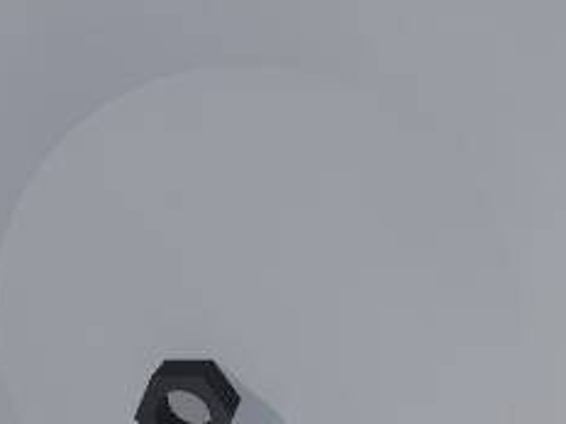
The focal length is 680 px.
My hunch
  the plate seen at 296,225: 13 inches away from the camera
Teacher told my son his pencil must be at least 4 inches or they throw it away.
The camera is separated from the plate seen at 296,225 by 5.5 inches.
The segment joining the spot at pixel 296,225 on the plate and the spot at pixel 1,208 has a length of 2.7 inches.
